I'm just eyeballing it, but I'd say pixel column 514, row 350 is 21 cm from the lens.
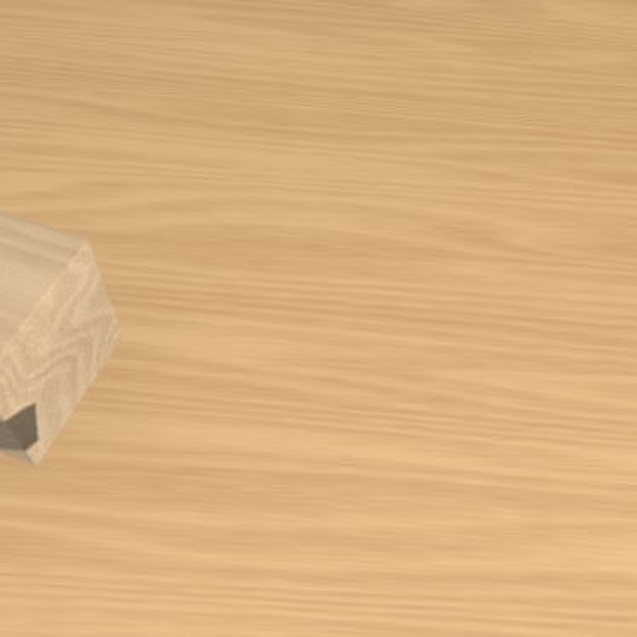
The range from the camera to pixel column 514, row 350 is 19.8 cm.
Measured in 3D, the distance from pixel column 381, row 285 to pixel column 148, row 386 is 6.6 cm.
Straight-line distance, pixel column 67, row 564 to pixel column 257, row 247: 9.4 cm.
